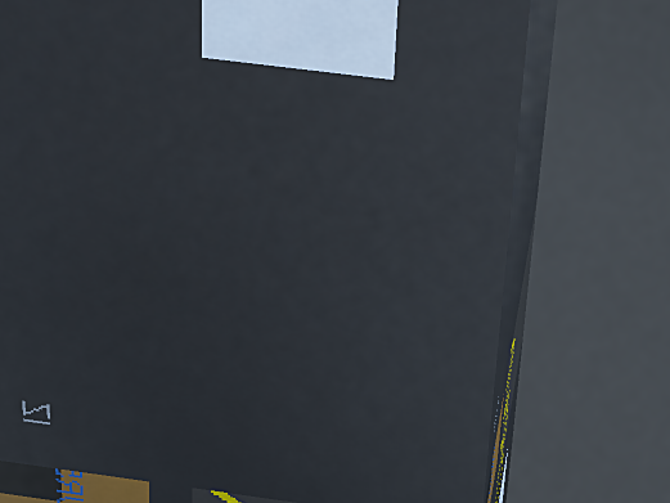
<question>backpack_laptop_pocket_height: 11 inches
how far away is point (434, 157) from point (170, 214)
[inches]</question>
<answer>1.2 inches</answer>
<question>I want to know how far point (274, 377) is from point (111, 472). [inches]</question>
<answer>1.1 inches</answer>
